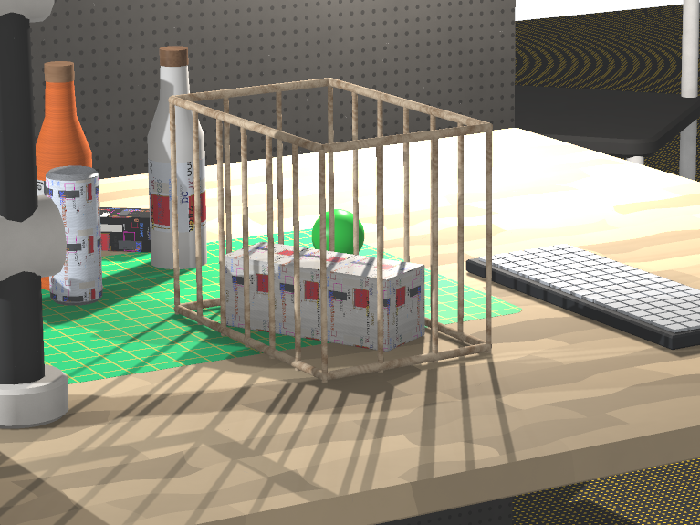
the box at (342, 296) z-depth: 2.56 meters.
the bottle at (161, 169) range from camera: 2.84 meters.
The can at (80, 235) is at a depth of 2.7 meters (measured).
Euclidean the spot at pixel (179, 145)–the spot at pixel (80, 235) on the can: 0.18 meters.
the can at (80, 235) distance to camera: 2.7 meters.
